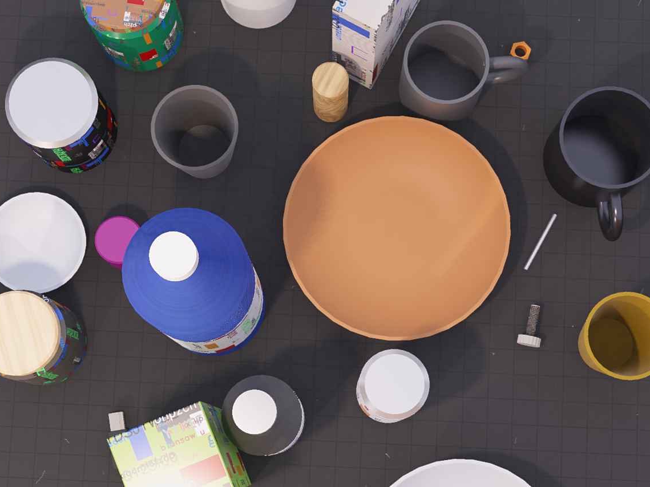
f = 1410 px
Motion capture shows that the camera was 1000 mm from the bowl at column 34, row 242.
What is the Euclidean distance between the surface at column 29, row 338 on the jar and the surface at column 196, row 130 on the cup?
about 206 mm
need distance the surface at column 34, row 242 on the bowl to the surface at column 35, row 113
about 115 mm
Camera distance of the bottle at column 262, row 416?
about 795 mm
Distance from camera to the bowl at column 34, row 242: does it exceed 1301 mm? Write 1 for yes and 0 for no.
0
